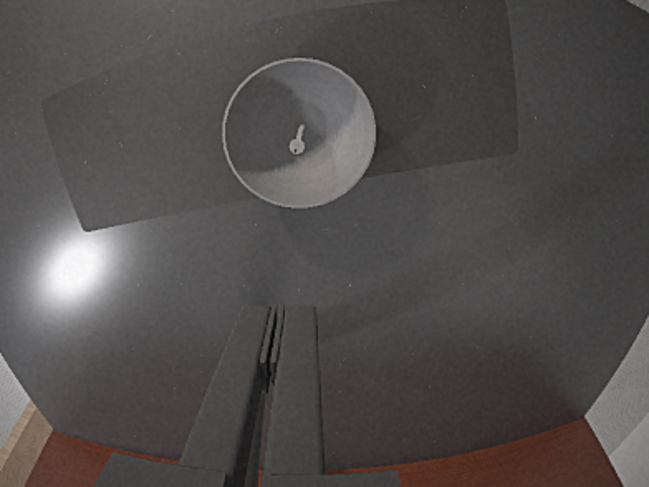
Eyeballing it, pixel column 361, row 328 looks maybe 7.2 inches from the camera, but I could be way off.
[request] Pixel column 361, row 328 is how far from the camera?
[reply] about 23.2 inches
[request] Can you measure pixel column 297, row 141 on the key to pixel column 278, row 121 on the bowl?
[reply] about 1.4 inches
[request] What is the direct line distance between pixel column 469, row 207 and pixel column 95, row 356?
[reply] about 30.8 inches
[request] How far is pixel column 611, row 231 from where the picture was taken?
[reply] about 21.1 inches
